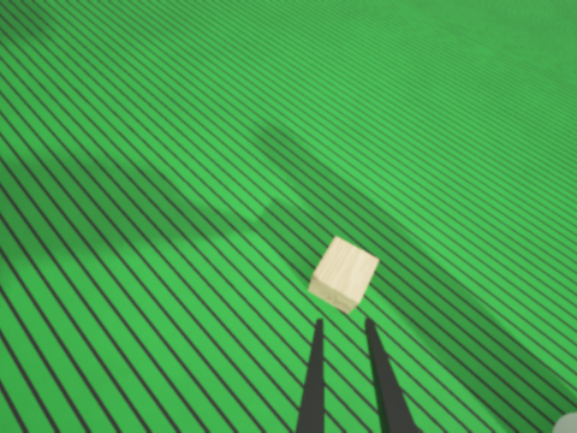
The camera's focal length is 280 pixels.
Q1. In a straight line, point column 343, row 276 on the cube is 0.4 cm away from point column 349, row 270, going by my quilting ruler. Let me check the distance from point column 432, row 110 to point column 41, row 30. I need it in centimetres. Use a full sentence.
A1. The vector from point column 432, row 110 to point column 41, row 30 has a length of 31.7cm.

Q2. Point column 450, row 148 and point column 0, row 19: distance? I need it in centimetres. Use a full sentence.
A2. Point column 450, row 148 and point column 0, row 19 are 36.6cm apart.

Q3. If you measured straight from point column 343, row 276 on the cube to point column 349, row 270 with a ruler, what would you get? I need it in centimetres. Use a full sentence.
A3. A string stretched from point column 343, row 276 on the cube to point column 349, row 270 would measure 0.4cm.

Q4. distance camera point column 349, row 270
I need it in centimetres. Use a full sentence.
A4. Point column 349, row 270 is at a depth of 11.9cm.

